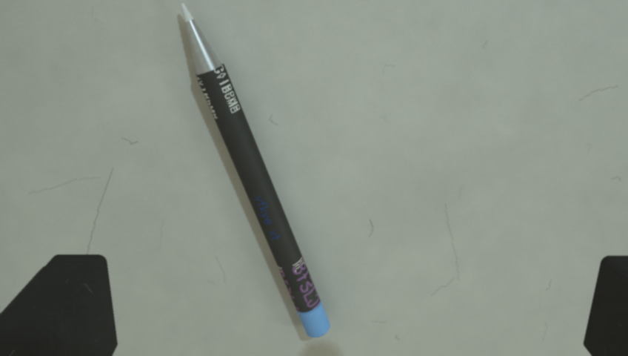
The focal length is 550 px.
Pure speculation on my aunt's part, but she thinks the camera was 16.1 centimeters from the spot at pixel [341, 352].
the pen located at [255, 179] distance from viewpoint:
19.8 centimeters
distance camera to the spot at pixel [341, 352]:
24 centimeters
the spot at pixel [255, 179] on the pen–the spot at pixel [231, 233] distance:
3 centimeters
